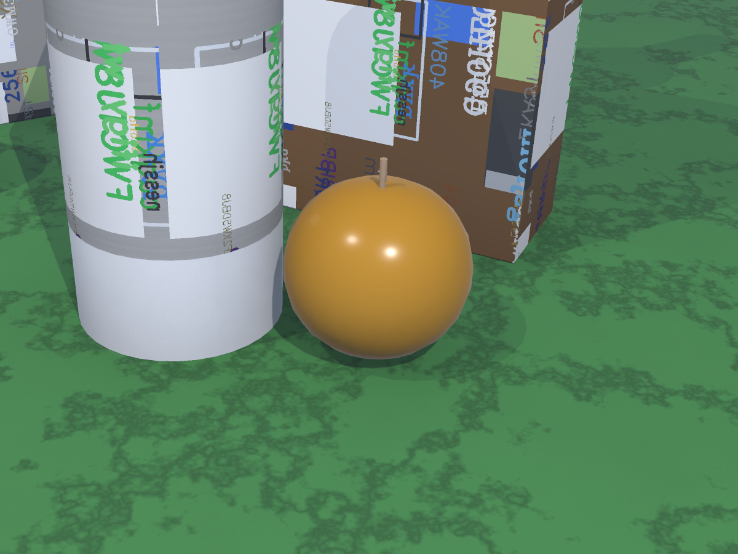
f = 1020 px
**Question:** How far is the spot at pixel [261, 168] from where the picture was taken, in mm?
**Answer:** 336

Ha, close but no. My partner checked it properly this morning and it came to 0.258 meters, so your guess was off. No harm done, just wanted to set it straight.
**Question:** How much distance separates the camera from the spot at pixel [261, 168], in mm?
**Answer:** 258

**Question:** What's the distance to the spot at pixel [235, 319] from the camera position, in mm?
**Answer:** 272

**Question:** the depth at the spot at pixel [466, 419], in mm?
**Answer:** 254

